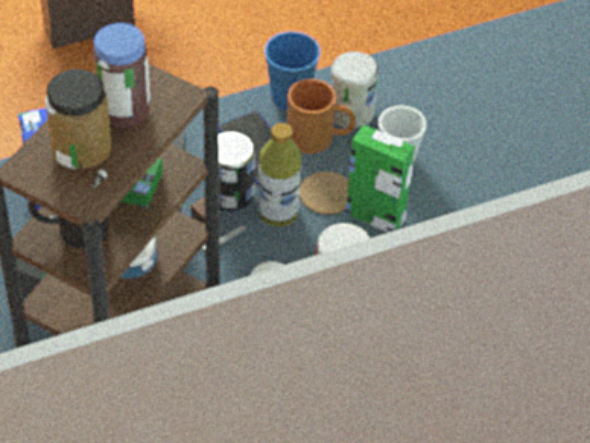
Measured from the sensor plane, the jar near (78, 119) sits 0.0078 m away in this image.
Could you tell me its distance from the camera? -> I think there's been a mix-up: it looks like 1.85 m, not 0.0078 m.
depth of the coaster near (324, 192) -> 2.48 m
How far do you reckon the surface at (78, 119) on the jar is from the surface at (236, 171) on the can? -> 0.55 m
